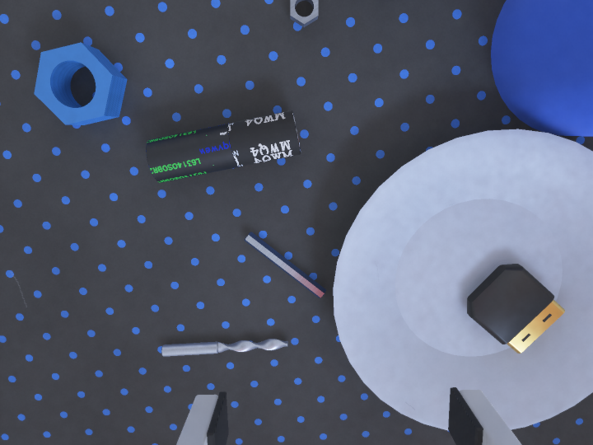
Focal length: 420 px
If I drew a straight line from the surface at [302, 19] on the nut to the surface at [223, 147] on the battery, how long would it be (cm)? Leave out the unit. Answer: 6.9
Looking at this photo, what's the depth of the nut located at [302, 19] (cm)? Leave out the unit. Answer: 19
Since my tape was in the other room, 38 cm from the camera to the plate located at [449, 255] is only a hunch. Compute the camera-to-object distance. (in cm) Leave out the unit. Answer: 21.7
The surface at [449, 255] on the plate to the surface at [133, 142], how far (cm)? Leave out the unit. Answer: 17.2
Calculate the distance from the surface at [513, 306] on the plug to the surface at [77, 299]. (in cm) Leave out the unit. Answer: 23.1
